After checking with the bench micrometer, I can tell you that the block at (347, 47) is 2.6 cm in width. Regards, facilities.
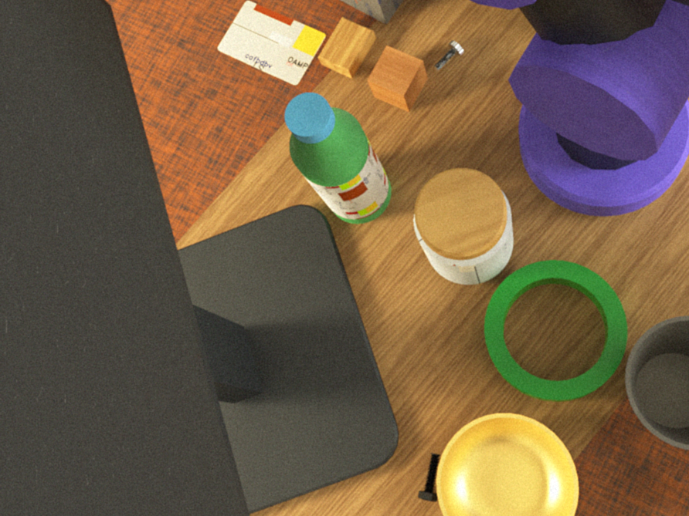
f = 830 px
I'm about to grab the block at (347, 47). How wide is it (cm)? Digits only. 2.6
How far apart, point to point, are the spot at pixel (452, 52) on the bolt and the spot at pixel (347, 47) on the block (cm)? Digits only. 6.6
